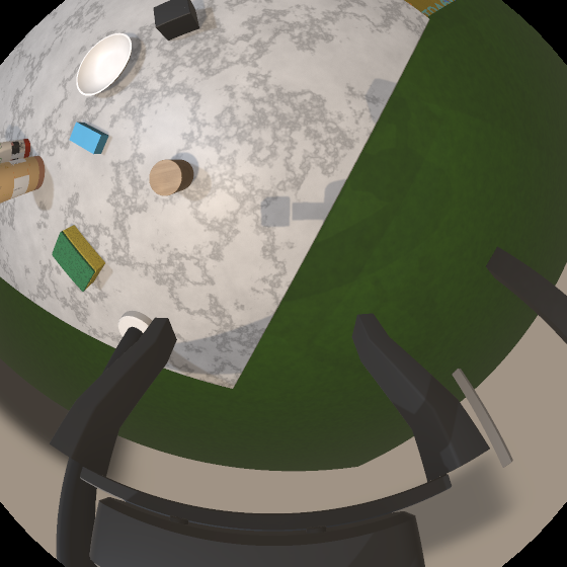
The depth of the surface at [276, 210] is 11.5 inches.
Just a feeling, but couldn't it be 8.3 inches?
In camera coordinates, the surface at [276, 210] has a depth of 11.5 inches.
